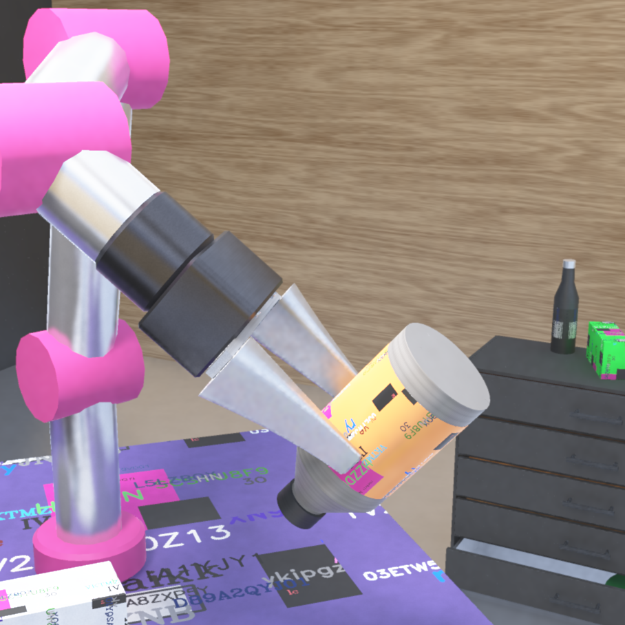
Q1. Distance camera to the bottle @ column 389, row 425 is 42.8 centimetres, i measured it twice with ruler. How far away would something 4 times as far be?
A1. 171.2 centimetres

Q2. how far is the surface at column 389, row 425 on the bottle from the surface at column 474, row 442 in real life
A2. 144.7 centimetres

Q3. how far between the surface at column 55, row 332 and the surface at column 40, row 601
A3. 24.8 centimetres

